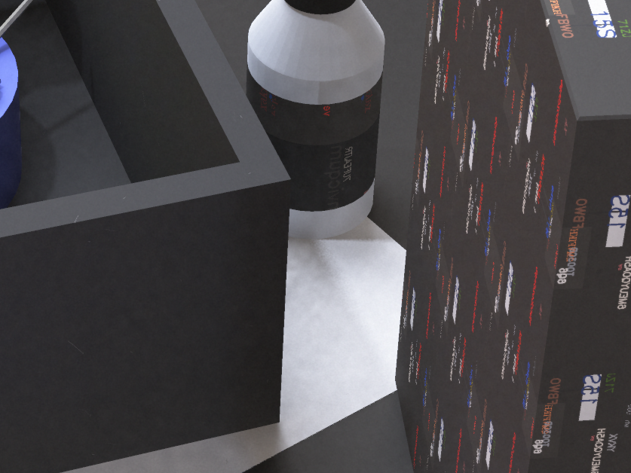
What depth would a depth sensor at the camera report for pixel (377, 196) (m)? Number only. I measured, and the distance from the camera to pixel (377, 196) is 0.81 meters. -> 0.81
